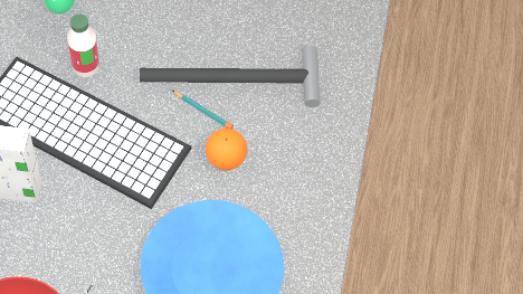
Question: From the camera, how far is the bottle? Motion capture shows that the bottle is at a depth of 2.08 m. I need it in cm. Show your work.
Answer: Depth = 208.0 cm (as stated)
Answer: 208.0 cm
